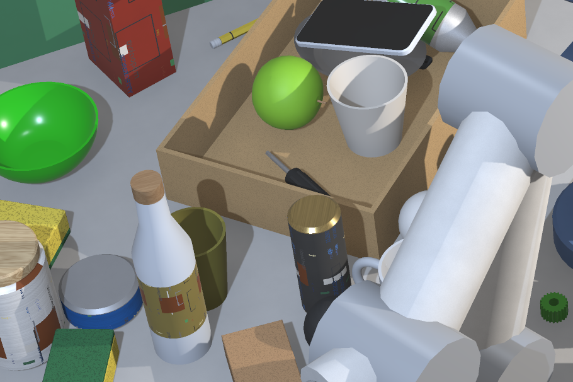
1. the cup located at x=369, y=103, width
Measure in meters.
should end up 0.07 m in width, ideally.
0.08
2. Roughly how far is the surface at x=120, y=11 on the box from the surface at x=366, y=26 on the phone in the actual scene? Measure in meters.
0.27
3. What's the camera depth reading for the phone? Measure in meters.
2.35
